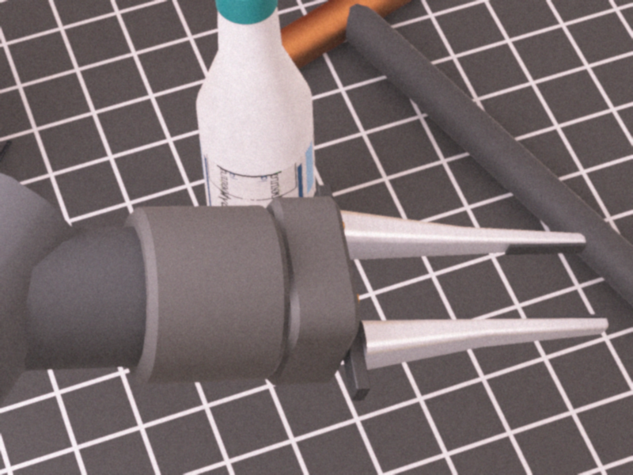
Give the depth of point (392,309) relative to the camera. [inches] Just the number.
42.3
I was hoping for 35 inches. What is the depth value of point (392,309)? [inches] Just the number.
42.3
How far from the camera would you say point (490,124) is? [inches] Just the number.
44.1
